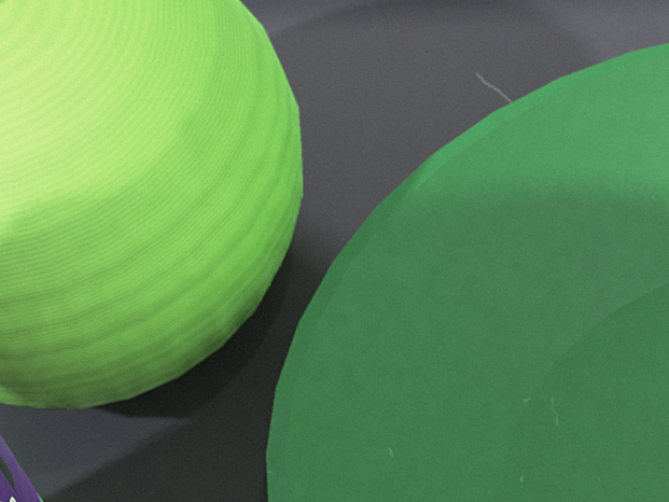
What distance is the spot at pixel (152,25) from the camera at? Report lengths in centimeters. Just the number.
39
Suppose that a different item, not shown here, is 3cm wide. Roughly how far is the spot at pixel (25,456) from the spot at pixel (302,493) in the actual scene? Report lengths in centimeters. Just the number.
7
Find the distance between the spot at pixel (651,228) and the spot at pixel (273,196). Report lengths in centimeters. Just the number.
6
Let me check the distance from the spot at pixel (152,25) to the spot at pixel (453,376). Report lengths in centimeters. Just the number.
7
